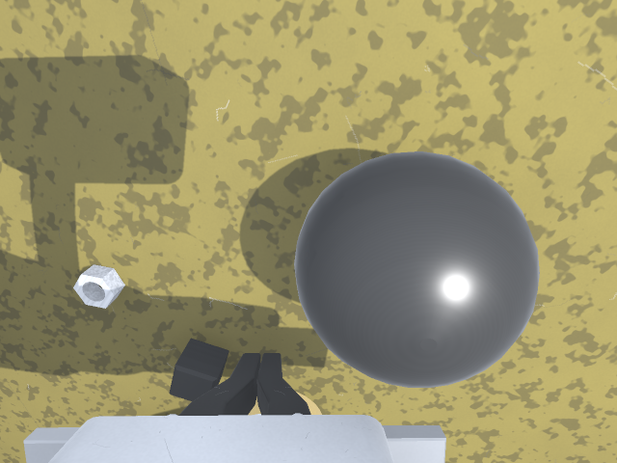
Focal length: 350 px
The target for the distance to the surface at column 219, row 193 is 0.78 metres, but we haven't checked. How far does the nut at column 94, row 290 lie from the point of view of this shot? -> About 0.159 metres.
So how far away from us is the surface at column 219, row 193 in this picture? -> About 0.136 metres.
